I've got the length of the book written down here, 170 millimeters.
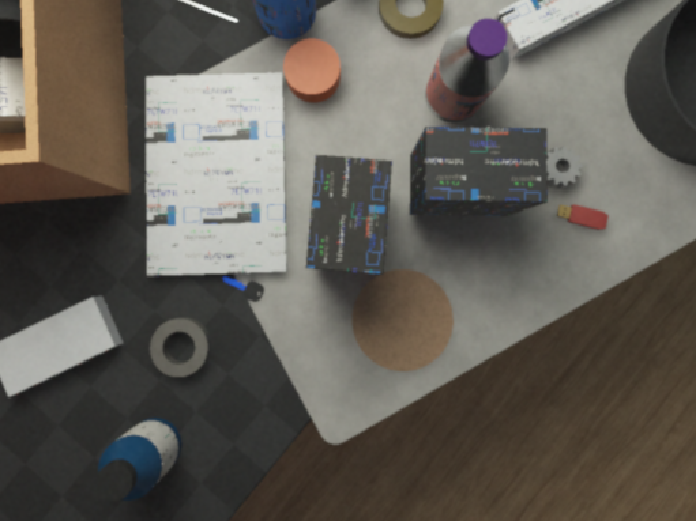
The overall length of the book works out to 170 millimeters.
